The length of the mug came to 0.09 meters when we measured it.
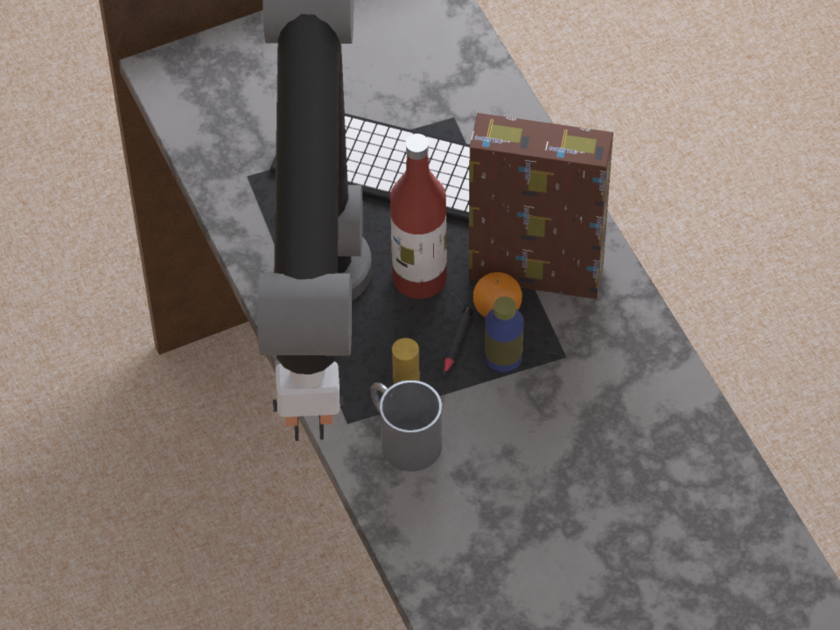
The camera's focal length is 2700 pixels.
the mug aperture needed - 0.06 meters.
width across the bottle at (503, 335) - 0.04 meters.
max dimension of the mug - 0.09 meters.
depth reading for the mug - 2.7 meters.
